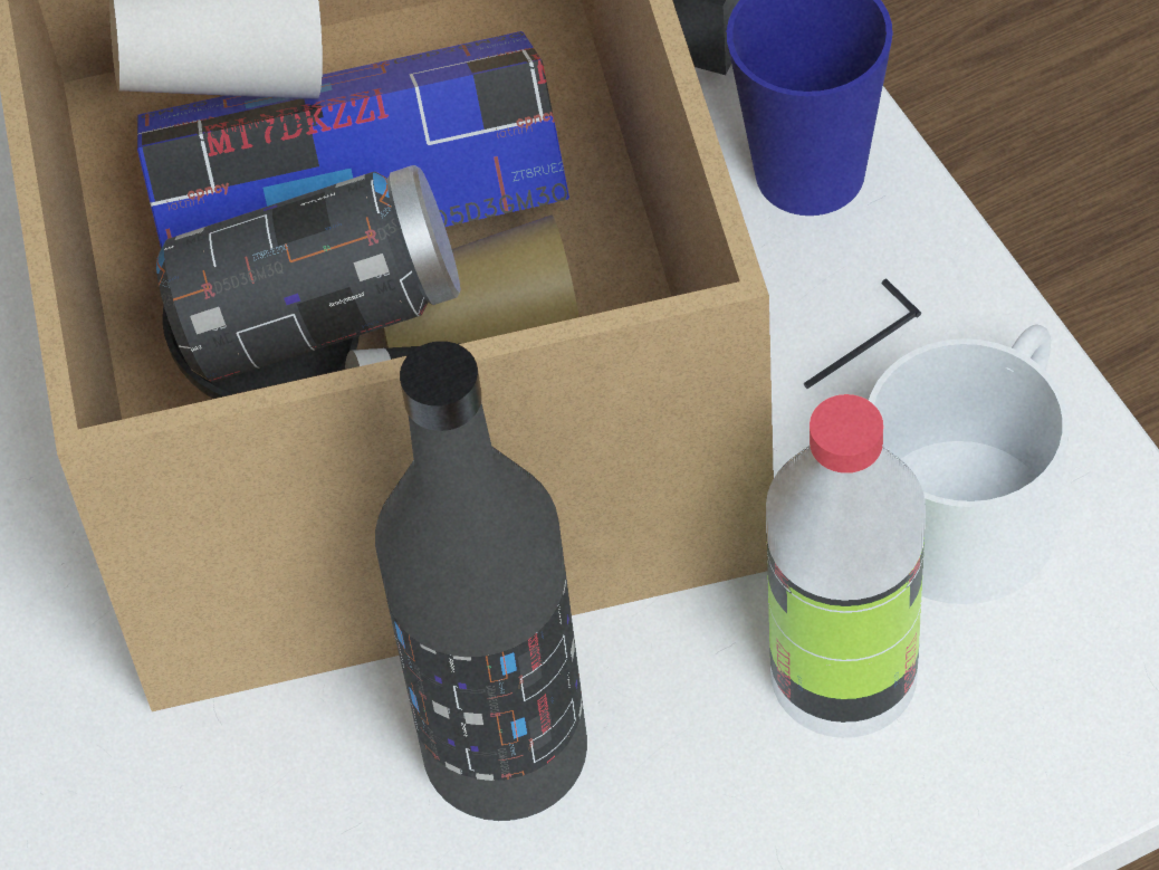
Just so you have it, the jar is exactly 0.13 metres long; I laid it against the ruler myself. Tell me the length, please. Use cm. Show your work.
Physical size ≈ 13.0 cm (from the question)
No estimate is needed, so the answer is 13.0 cm.
